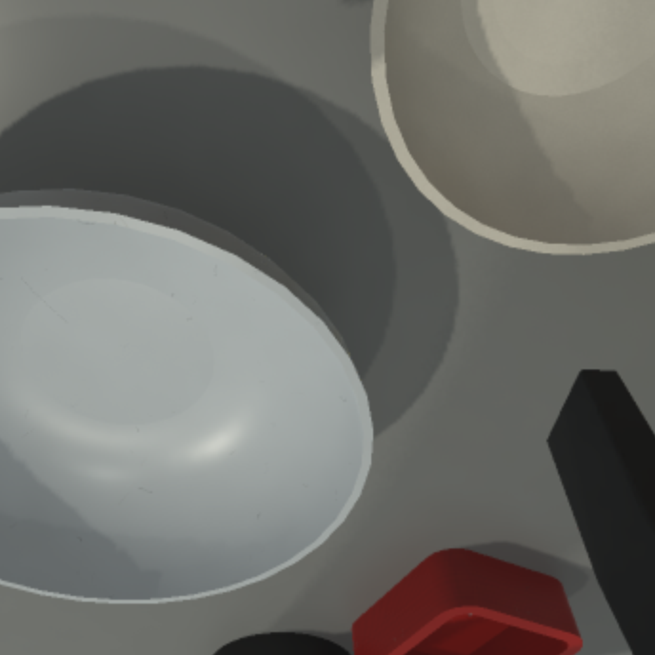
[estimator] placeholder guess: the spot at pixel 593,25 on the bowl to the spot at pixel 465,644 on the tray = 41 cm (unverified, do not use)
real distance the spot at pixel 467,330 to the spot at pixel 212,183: 10.8 cm
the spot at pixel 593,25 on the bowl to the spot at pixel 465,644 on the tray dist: 33.4 cm
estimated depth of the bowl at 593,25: 19.3 cm
